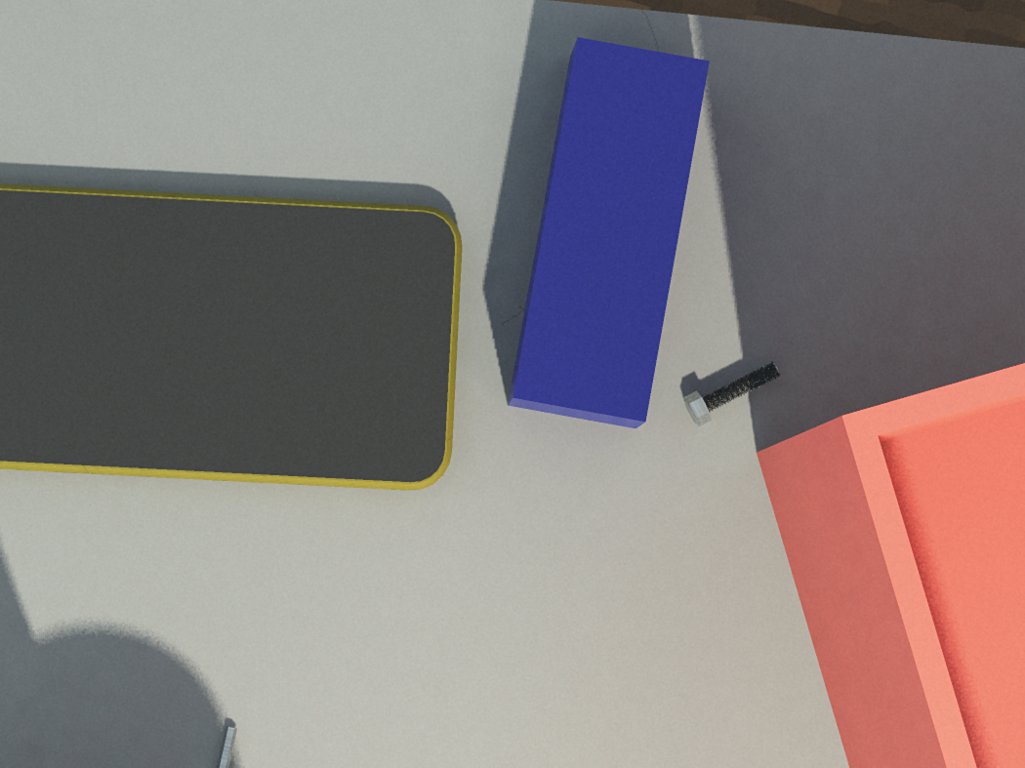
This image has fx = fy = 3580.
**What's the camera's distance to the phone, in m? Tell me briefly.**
Seen from the camera, the phone lies at a depth of 0.975 metres.

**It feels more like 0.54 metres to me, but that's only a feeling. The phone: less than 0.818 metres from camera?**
No.

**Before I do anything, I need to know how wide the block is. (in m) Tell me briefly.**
The block measures 0.037 metres across.

